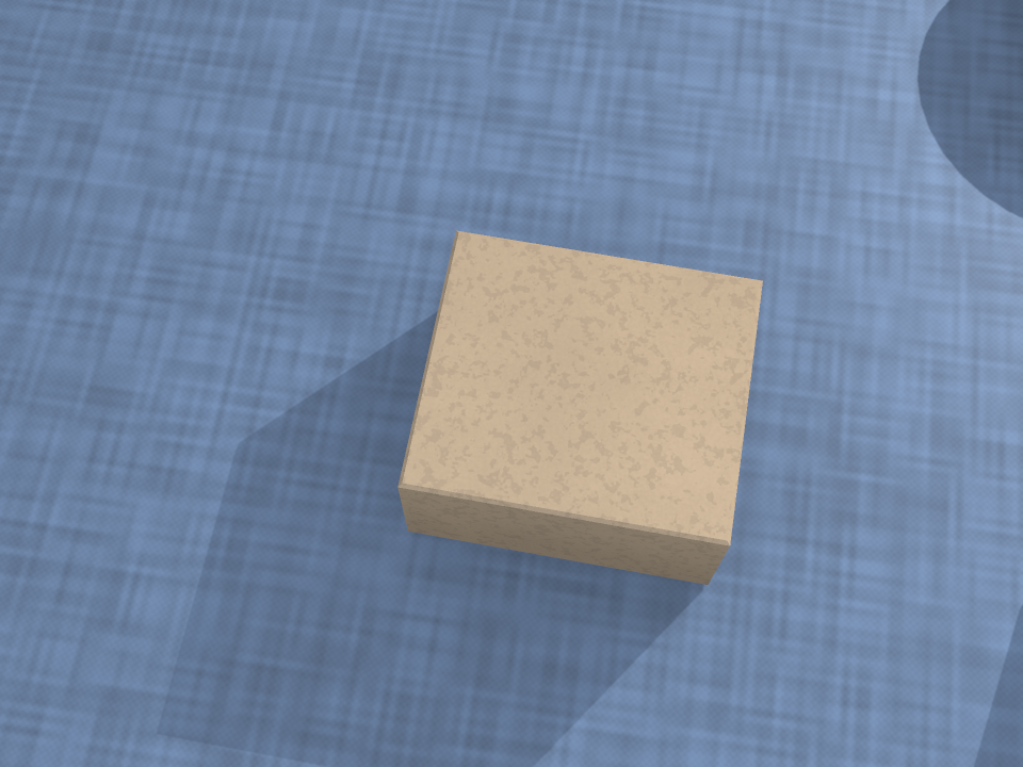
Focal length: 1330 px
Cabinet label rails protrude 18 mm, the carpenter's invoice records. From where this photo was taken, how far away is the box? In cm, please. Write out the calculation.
Actual span: about 6.9 cm
Opposite edges: (422, 380), (742, 434)
Span in the image = sqrt((742 - 422)^2 + (434 - 380)^2) = 325 px
Distance from the camera = focal length * actual span / span in the image = 1330 * 6.9 / 325 = 28.2 cm
